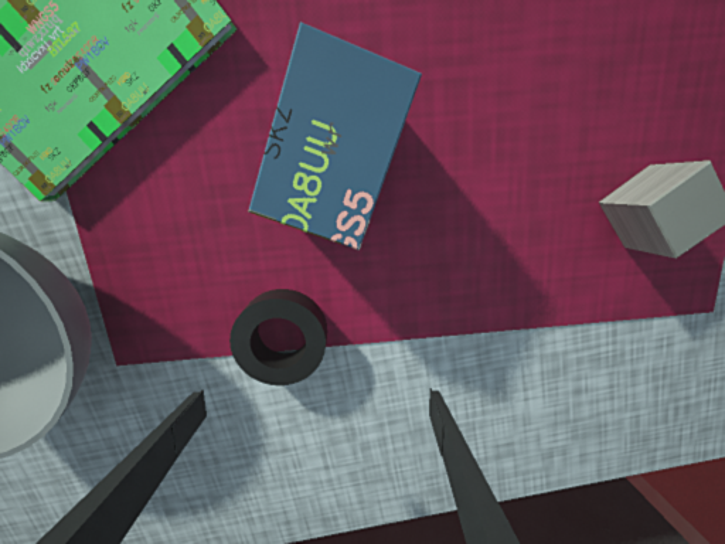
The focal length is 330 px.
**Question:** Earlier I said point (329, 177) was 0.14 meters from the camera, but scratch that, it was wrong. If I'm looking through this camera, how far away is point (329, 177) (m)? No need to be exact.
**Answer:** 0.13 meters.

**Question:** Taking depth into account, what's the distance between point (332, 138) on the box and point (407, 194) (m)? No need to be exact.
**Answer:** 0.08 meters.

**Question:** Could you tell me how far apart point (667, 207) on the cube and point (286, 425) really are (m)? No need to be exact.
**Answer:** 0.26 meters.

